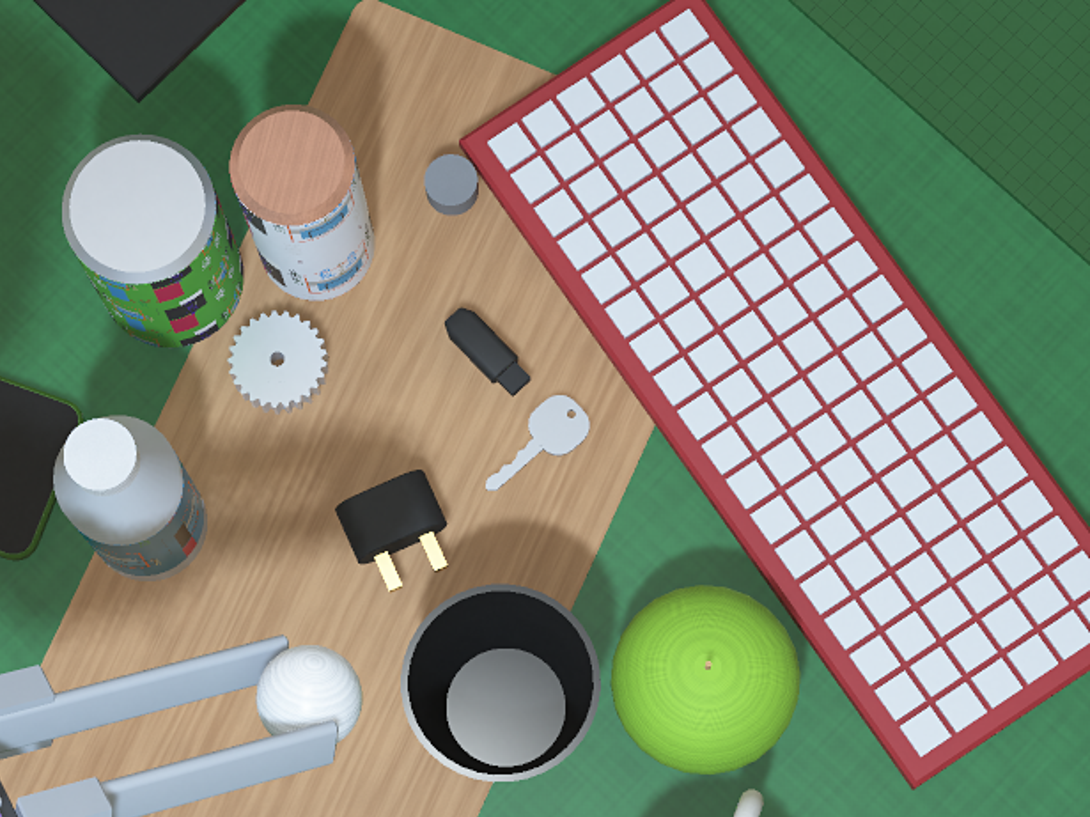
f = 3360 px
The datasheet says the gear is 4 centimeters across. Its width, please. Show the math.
Real size ~ 4.0 cm, as given
Answer: 4.0 cm
